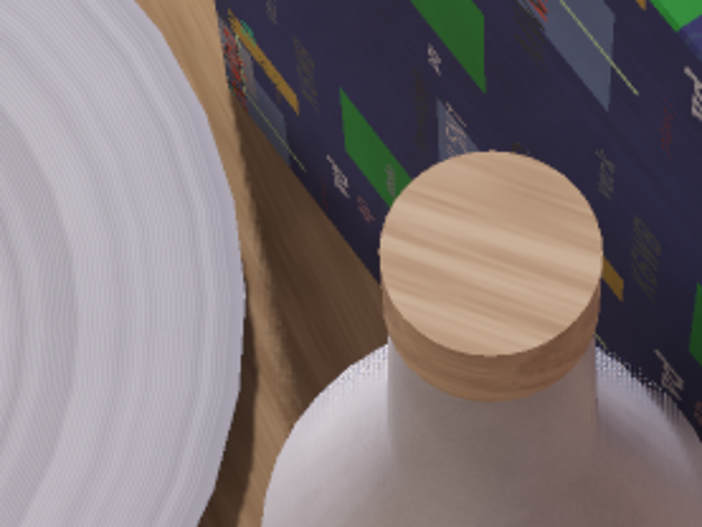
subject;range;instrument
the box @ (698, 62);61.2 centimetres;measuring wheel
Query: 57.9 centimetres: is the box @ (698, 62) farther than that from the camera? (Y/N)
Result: Y
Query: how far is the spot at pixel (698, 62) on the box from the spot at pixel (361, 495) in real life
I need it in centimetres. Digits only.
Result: 9.8
